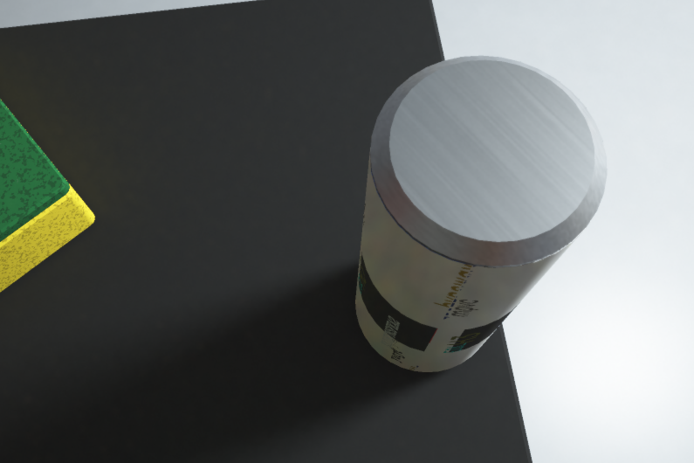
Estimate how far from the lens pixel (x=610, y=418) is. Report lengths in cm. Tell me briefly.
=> Maybe 103 cm.
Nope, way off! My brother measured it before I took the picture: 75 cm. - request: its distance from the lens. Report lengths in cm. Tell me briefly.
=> Based on your figure, 75 cm.
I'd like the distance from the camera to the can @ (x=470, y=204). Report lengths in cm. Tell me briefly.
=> That's 11.3 cm.
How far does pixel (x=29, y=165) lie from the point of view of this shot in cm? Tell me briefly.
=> It's 19.2 cm away.
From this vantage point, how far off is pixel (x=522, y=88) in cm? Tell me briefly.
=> That's 12 cm.
